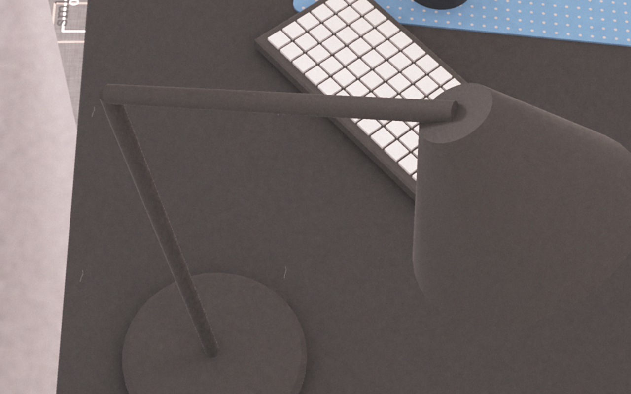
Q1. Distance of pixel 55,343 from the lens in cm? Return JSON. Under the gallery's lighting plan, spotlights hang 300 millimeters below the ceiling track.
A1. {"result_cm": 164.1}

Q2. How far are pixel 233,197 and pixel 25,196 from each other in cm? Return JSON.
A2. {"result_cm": 51.3}

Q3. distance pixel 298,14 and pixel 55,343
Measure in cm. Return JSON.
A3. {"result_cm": 76.6}

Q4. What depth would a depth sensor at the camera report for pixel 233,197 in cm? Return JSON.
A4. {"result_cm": 100.7}

